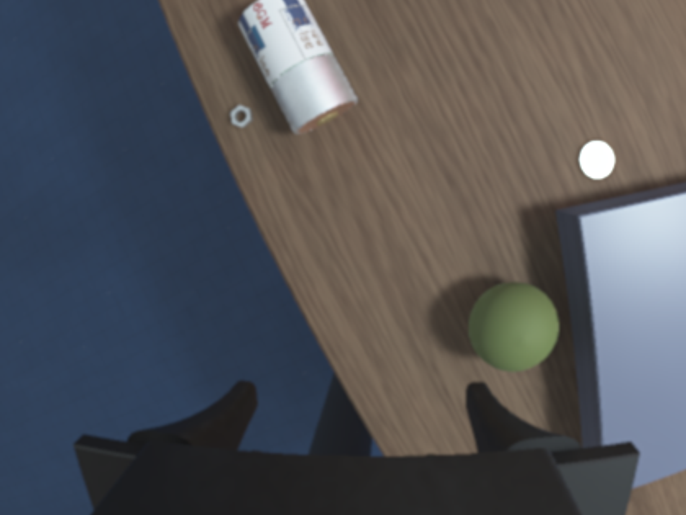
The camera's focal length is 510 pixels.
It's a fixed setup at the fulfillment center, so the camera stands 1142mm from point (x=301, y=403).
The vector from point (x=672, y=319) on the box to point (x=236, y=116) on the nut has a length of 237mm.
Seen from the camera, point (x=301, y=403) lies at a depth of 1142mm.
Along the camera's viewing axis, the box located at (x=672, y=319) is 208mm out.
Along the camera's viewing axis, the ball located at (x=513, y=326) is 211mm out.
